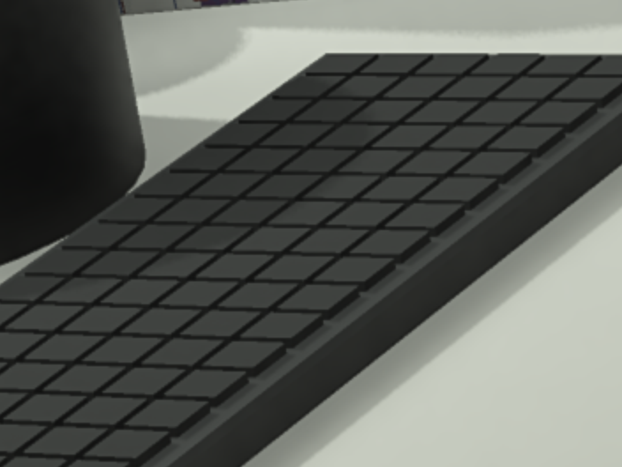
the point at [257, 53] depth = 1.86 m
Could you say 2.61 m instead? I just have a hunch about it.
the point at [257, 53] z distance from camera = 1.86 m
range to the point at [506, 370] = 1.57 m
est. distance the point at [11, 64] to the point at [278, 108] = 0.09 m
